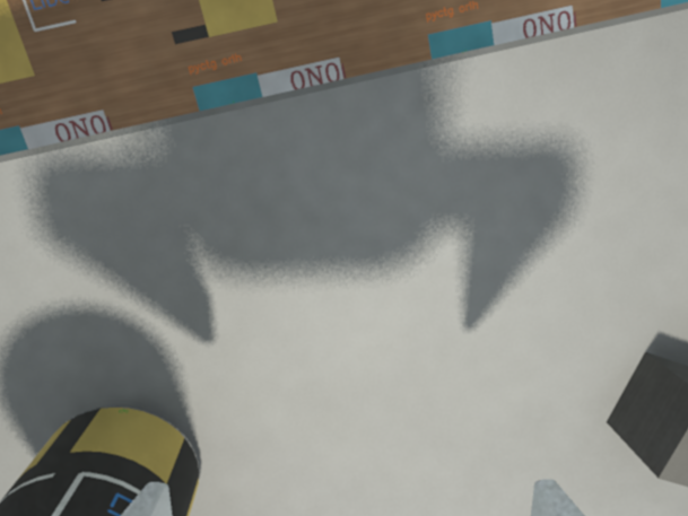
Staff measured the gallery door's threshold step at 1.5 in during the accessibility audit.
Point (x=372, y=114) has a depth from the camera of 6.2 in.
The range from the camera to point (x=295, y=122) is 6.2 in.
